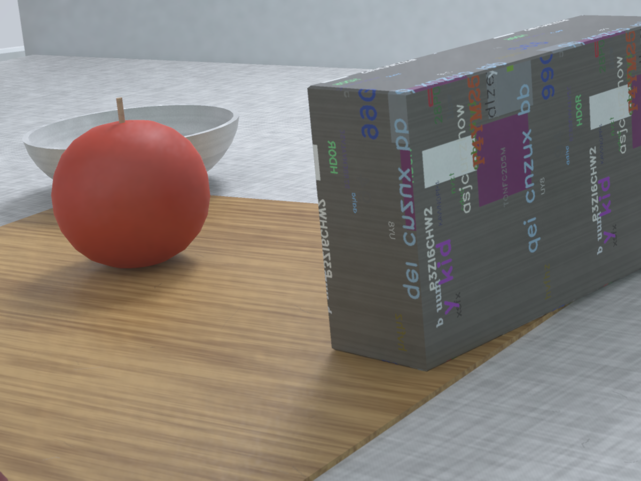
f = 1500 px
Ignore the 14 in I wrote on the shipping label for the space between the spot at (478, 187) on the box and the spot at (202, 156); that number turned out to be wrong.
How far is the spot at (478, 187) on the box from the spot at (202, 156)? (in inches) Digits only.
10.7
